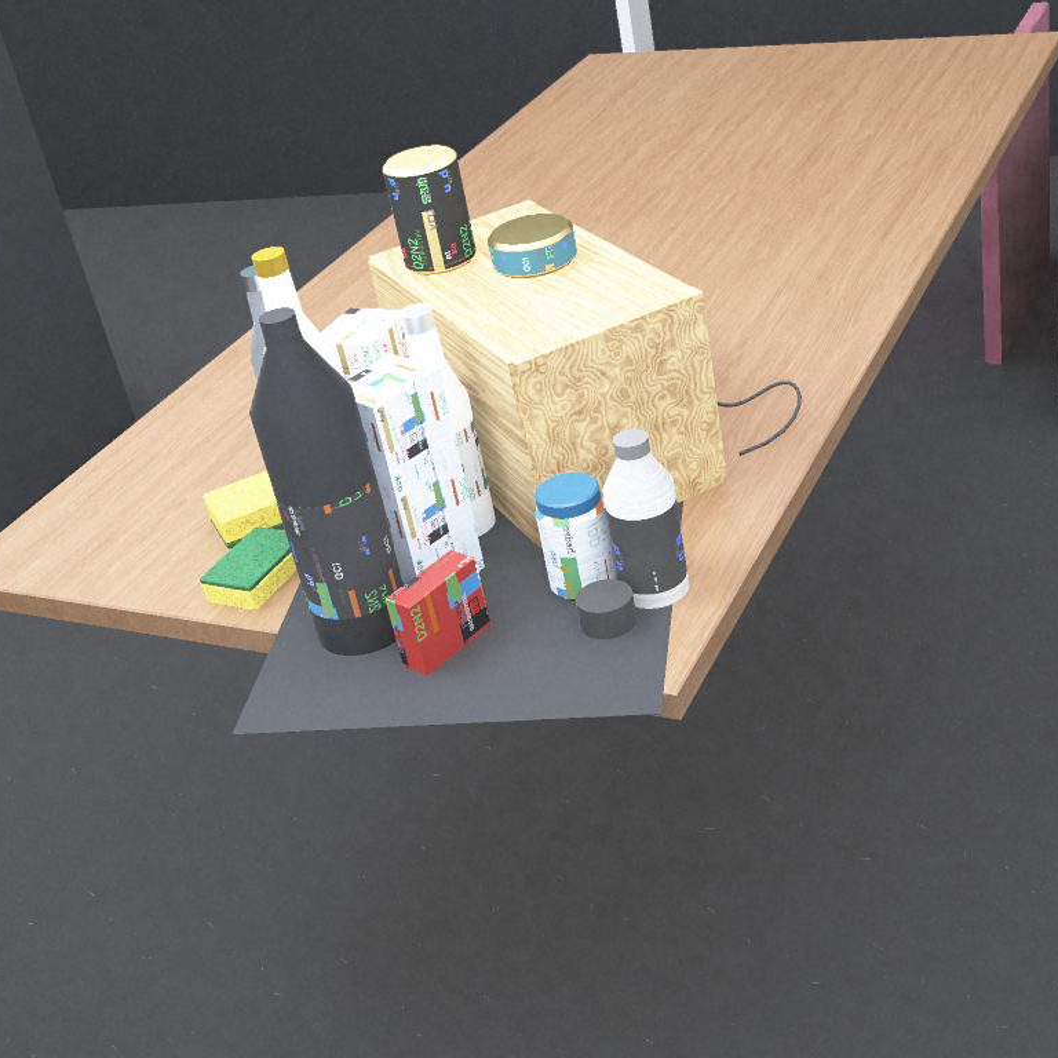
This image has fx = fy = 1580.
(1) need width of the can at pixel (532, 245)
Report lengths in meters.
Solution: ~0.08 m
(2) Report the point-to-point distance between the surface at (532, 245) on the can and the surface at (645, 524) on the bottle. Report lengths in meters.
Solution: ~0.33 m
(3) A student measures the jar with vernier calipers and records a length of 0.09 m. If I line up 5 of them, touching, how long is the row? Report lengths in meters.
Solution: 0.45 m
